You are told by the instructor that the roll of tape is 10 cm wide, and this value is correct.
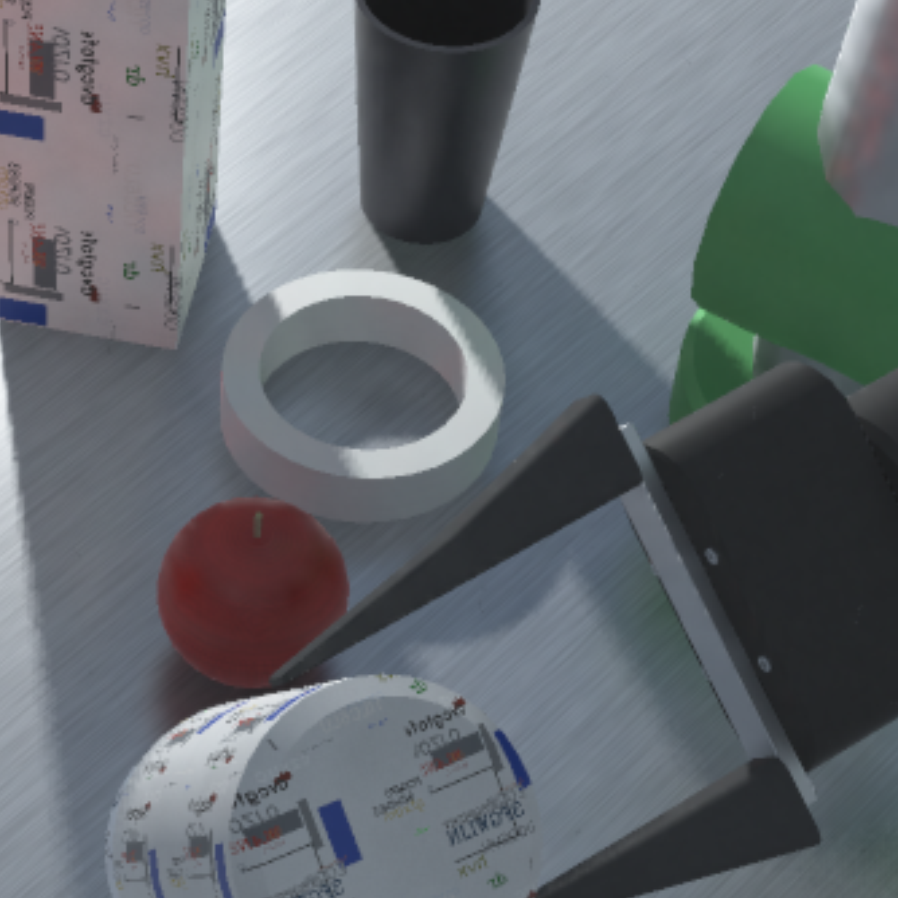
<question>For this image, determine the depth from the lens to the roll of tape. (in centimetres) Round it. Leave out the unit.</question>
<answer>116</answer>
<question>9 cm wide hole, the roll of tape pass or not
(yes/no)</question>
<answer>no</answer>
